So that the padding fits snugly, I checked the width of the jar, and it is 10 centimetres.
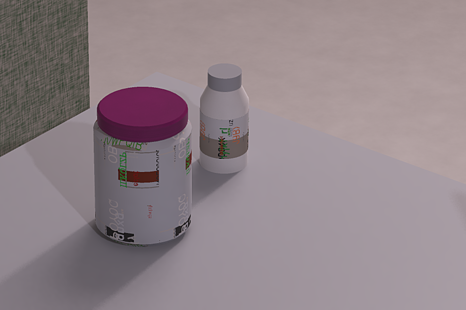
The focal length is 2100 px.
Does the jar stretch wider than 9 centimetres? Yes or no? yes
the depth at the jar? 213 centimetres
